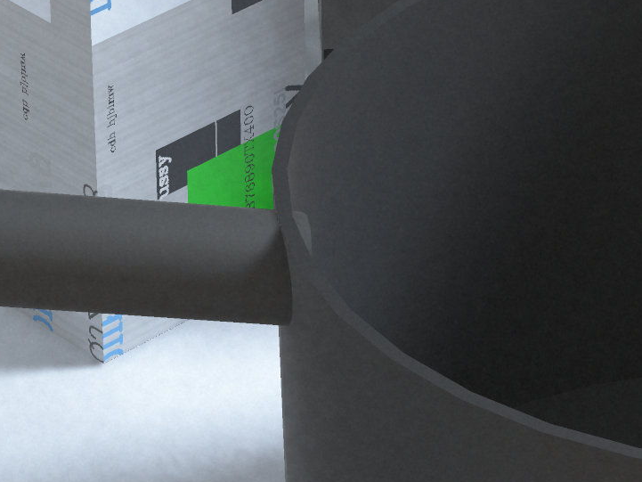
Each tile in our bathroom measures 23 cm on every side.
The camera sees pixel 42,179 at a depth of 99 cm.
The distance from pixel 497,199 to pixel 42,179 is 11 cm.
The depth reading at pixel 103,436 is 98 cm.
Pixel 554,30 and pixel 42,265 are 16 cm apart.
